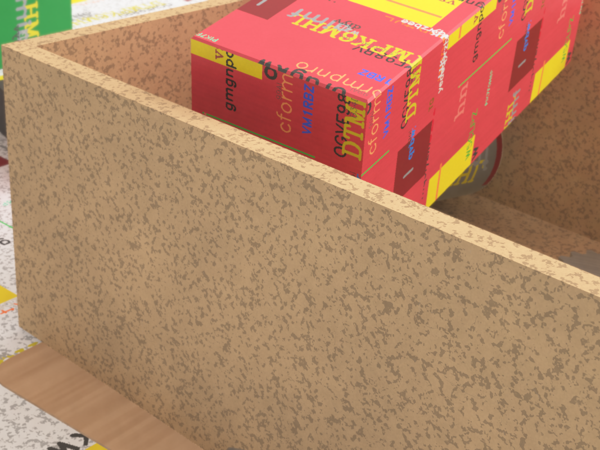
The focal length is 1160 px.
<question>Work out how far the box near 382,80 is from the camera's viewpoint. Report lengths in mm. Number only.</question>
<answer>363</answer>
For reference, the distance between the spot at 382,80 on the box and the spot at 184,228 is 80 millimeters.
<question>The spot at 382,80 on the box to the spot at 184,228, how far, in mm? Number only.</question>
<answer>80</answer>
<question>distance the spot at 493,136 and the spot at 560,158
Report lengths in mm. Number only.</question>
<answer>108</answer>
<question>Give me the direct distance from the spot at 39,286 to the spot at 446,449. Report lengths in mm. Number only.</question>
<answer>197</answer>
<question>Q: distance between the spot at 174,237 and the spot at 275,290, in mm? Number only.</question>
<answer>47</answer>
